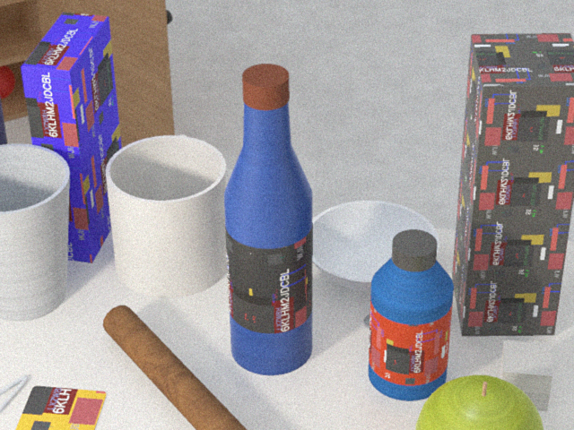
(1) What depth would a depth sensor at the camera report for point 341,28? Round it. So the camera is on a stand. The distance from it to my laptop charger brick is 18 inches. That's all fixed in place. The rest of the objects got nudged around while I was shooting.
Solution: 125 inches
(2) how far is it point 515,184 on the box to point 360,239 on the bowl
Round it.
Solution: 8 inches
